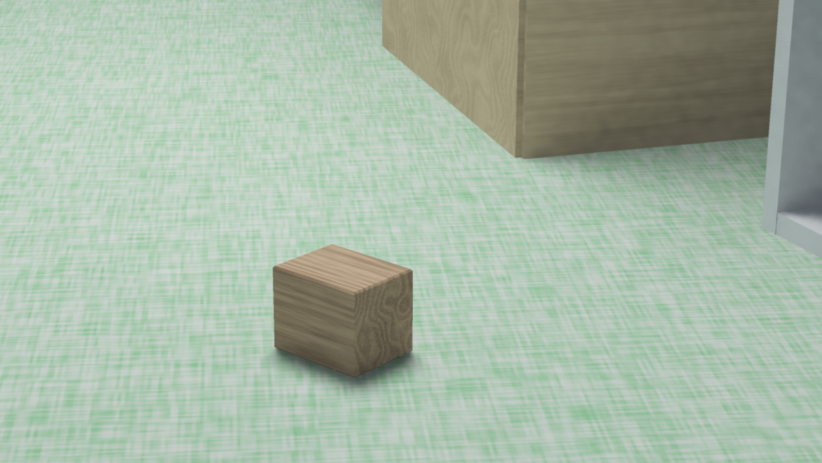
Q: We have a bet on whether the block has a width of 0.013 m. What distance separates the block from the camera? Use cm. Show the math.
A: Actual size ≈ 5.4 cm
Edges: (273, 310), (412, 310)
Apparent size = 412 − 273 = 139 px
Focal length ≈ 1780 px
Depth = focal length × actual size / apparent size = 1780 × 5.4 / 139 = 69.2 cm
